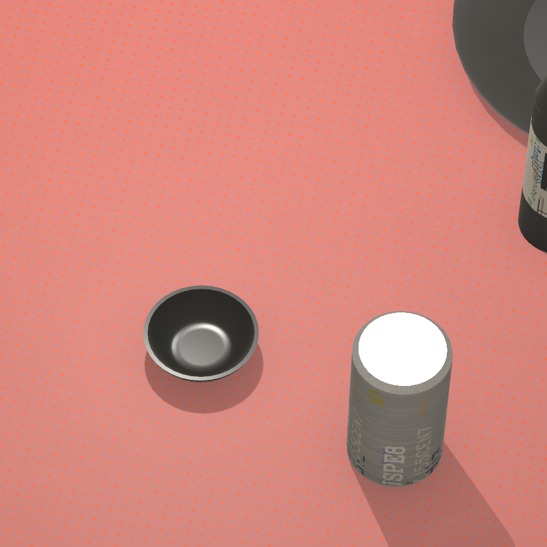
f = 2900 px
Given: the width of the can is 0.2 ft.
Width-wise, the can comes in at 0.2 ft.
